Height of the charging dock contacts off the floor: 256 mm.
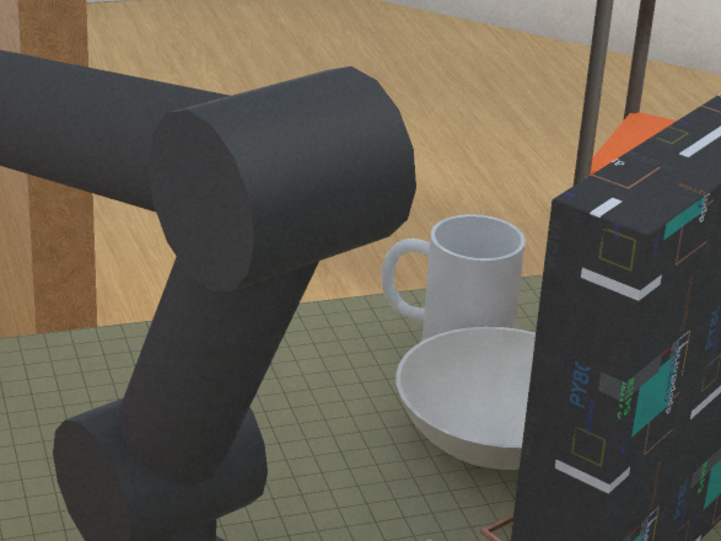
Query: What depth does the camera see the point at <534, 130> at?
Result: ~3444 mm
